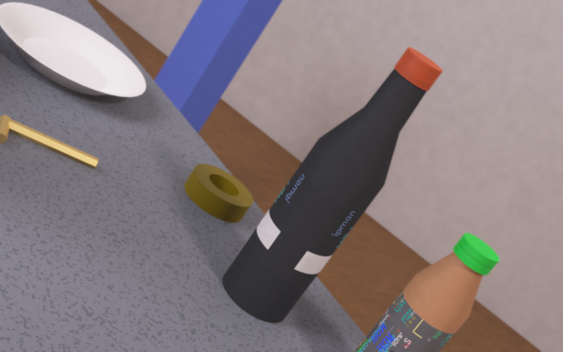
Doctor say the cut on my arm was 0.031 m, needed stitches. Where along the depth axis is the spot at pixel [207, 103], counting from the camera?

2.349 m

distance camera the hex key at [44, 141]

0.671 m

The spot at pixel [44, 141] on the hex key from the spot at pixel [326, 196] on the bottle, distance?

0.236 m

